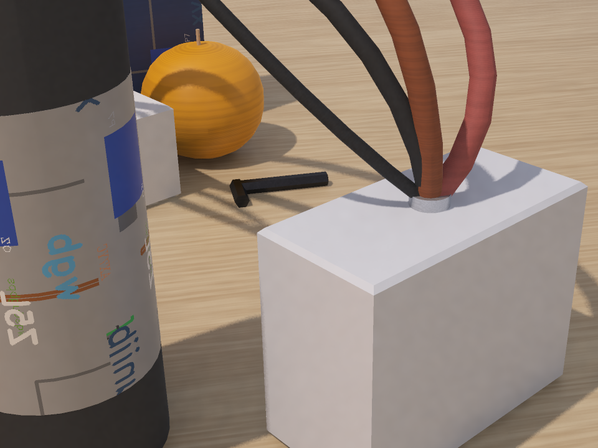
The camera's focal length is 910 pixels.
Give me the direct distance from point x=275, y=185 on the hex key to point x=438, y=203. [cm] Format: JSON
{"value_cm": 24.8}
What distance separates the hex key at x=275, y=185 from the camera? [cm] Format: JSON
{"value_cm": 56.6}
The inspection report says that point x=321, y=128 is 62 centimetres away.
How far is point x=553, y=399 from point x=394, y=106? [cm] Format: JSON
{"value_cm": 14.2}
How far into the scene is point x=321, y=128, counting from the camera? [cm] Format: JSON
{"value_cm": 62}
